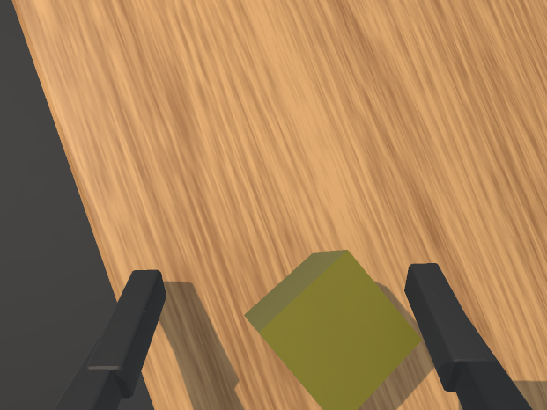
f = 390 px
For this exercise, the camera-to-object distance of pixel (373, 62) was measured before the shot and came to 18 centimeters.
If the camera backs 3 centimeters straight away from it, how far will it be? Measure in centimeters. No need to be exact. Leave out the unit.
21
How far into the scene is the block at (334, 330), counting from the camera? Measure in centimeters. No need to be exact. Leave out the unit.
12
